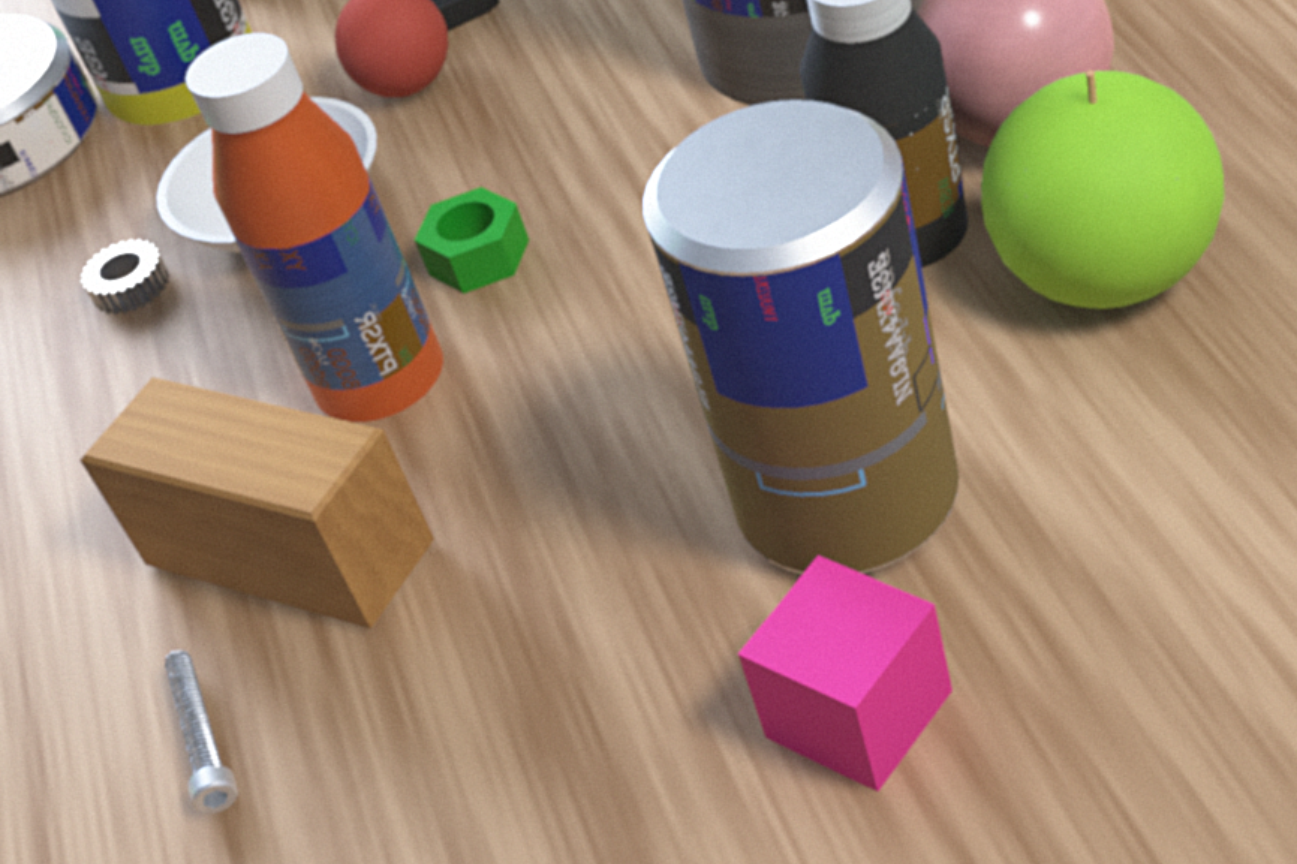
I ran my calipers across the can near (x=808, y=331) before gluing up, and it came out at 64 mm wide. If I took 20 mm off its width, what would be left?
44 mm
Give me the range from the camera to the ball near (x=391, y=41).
754 mm
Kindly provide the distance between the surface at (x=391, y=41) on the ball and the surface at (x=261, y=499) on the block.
251 mm
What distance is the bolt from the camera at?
562 mm
